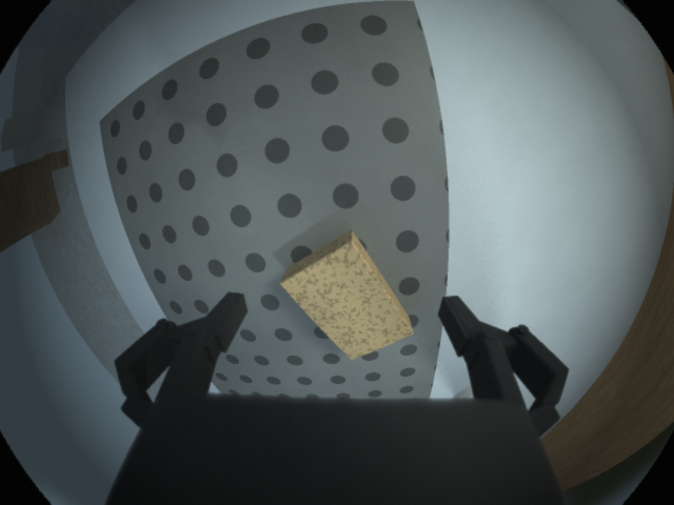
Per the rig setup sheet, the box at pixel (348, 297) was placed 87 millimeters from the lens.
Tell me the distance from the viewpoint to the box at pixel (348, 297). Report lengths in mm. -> It's 87 mm away.
